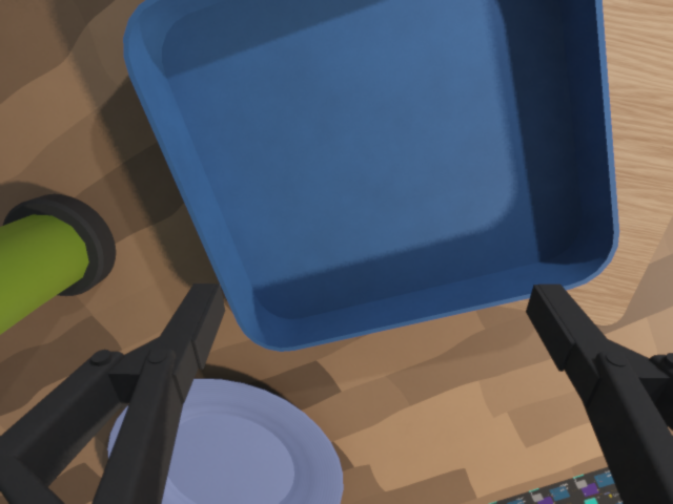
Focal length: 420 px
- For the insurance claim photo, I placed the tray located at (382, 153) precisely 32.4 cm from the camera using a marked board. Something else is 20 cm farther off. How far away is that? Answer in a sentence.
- That comes to 52.4 cm.
